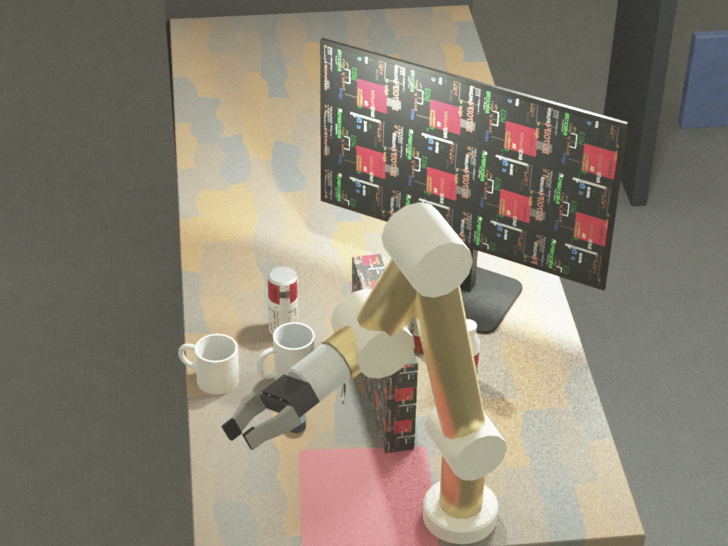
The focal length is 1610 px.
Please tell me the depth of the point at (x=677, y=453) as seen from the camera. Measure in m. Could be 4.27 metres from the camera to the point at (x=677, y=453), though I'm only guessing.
3.83
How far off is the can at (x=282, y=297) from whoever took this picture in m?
2.86
